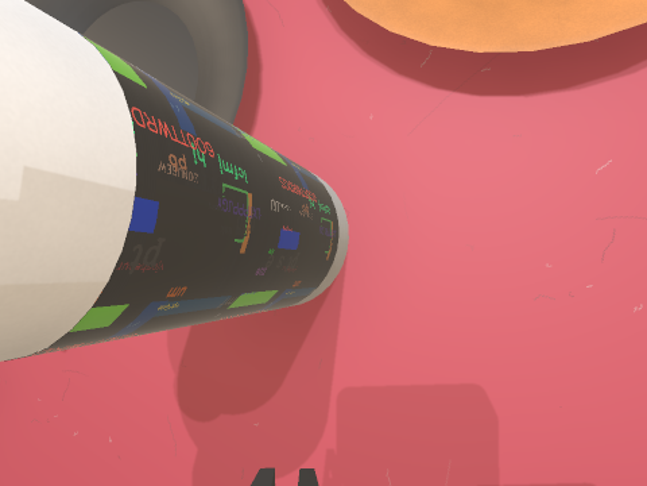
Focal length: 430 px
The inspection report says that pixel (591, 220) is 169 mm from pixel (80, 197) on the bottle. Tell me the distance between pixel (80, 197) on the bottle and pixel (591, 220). 169 mm
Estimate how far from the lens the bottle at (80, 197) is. 63 mm
